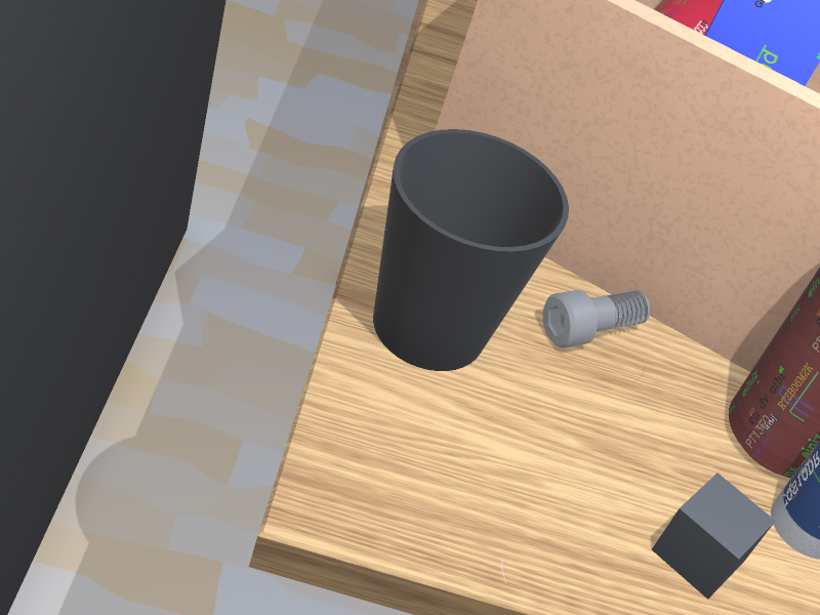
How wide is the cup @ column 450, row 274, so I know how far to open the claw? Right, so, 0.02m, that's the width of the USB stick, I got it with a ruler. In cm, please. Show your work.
Distance from the camera ≈ 63.5 cm
Edges: (389, 205), (520, 293)
Apparent span = √((520 - 389)² + (293 - 205)²) = 158 px
Focal length ≈ 1270 px
Physical span = distance from the camera · apparent span / focal length = 63.5 · 158 / 1270 = 7.9 cm
